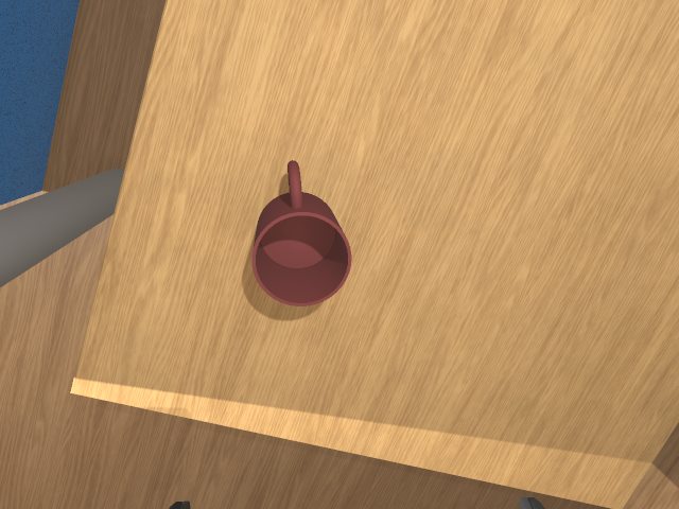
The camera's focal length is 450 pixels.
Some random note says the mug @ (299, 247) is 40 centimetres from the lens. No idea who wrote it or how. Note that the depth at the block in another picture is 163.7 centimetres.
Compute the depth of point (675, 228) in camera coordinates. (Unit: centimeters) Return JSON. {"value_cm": 52.9}
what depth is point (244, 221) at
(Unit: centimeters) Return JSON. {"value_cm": 46}
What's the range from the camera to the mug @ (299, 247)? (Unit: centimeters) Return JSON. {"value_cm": 47.2}
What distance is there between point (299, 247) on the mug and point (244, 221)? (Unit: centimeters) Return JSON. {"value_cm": 6.2}
